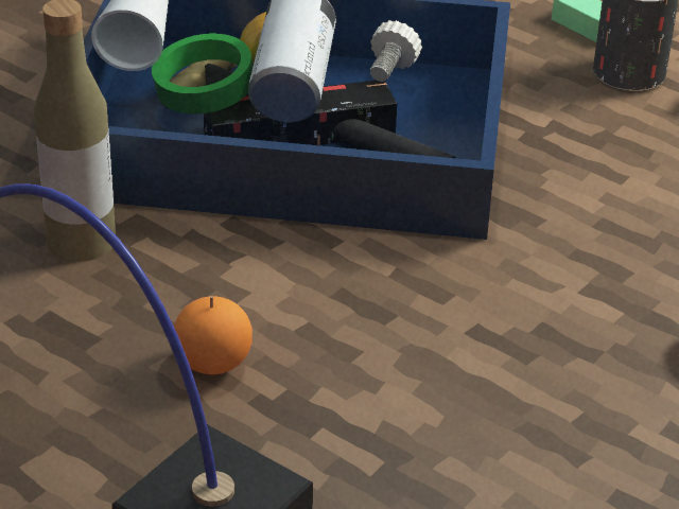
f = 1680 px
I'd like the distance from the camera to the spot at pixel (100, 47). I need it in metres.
Estimated at 1.6 m.

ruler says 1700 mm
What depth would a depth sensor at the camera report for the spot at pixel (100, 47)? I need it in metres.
1.7 m from the camera.

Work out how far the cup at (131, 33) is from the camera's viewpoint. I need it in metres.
The camera is 1.74 m from the cup at (131, 33).

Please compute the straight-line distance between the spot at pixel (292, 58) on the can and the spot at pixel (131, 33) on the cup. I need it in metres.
It comes to 0.23 m.

